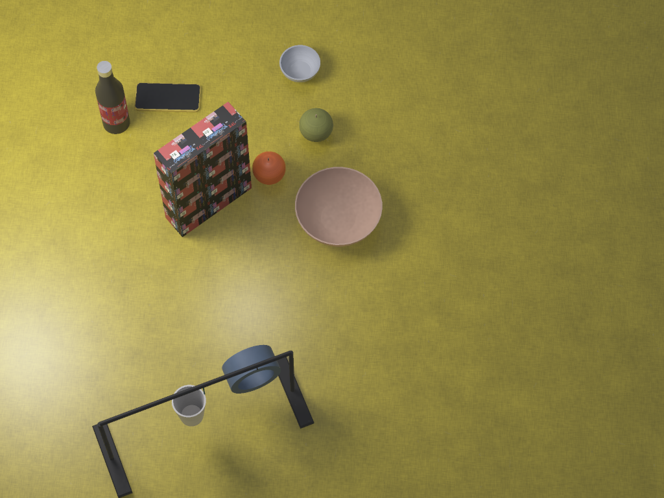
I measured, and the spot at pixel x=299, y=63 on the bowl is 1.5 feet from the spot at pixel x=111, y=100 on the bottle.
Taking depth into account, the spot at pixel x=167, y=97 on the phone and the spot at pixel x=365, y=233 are 1.8 feet apart.
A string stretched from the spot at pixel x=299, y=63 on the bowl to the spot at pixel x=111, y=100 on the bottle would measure 1.5 feet.
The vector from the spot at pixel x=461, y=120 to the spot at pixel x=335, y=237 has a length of 1.3 feet.
